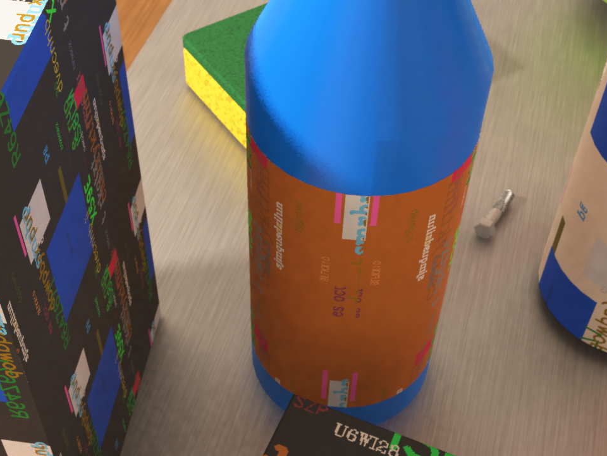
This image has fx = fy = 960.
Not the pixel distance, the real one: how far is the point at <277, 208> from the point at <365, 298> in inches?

1.5 inches

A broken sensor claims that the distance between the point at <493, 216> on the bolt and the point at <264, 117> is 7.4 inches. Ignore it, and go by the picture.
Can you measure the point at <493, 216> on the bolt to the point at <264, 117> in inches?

6.9 inches

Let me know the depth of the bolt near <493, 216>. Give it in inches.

15.6 inches

